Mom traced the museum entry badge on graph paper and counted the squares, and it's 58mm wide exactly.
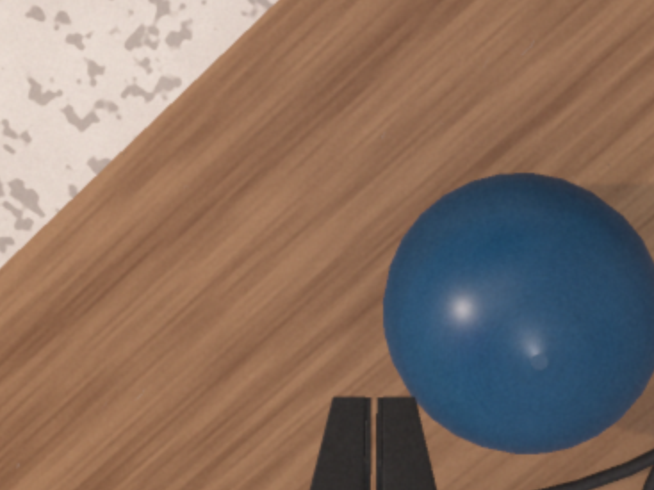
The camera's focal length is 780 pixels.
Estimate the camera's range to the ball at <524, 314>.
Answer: 171mm.
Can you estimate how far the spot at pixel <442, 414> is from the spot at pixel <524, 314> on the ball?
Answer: 37mm.
